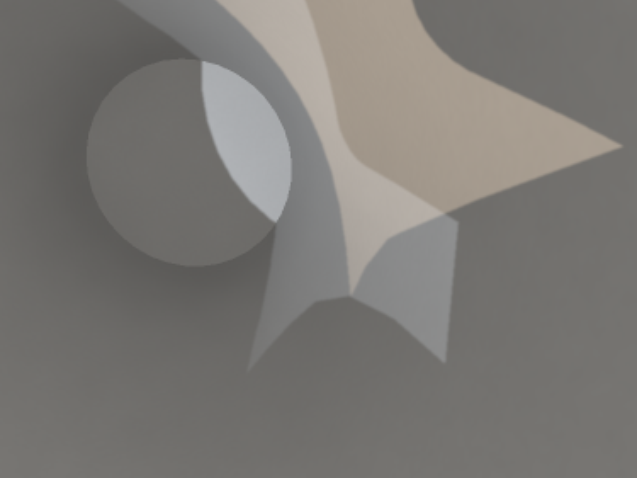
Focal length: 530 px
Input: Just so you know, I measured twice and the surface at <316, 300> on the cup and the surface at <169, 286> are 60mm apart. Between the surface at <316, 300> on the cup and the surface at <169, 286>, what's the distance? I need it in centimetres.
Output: 6 cm.
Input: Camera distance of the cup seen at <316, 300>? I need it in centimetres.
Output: 9.9 cm.
